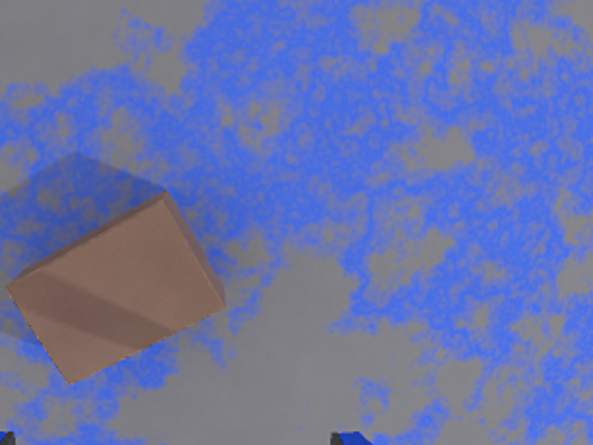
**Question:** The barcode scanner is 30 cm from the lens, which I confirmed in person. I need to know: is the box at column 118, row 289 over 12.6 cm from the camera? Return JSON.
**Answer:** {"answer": true}

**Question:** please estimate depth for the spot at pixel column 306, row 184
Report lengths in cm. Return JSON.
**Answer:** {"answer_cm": 20.9}

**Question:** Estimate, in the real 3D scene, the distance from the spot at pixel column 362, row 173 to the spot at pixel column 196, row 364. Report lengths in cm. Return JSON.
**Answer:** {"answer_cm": 9.3}

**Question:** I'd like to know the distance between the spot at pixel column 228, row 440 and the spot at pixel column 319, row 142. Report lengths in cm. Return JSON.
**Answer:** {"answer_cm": 12.1}

